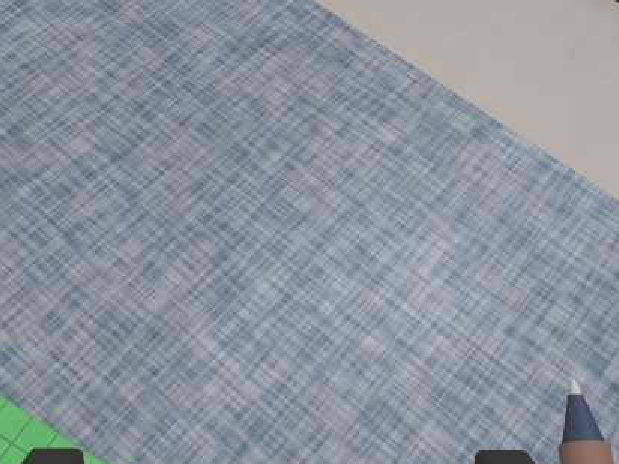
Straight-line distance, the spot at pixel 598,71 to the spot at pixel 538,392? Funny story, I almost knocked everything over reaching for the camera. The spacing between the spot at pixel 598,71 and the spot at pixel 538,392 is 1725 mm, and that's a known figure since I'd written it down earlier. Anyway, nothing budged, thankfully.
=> 1725 mm
